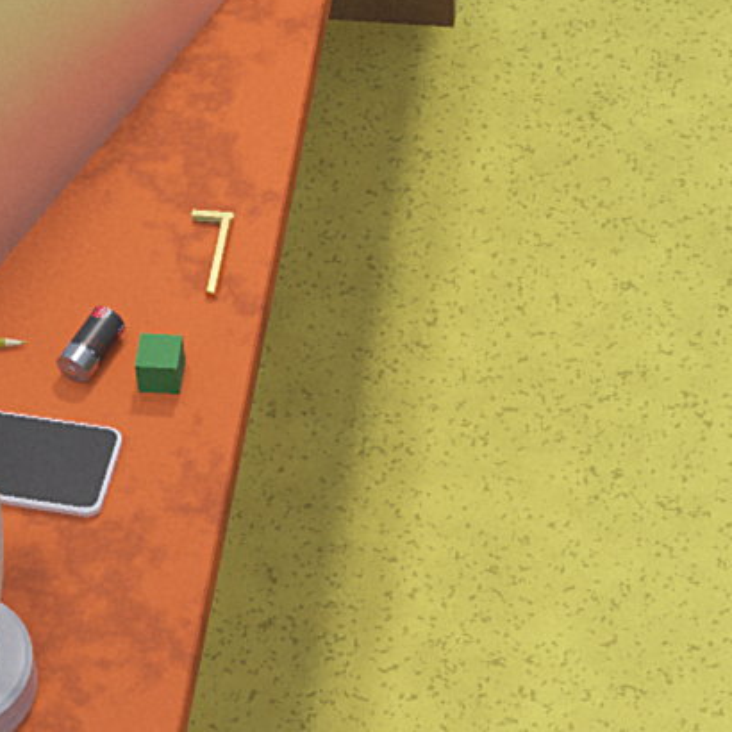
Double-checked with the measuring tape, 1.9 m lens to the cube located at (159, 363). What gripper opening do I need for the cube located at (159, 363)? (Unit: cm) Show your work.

Depth = 190.0 cm, as given
Opposite edges: (136, 362), (184, 364)
Apparent span = √((184 − 136)² + (364 − 362)²) = 48 px
Focal length ≈ 3320 px
True span = depth × apparent span / focal length = 190.0 × 48 / 3320 = 2.7 cm
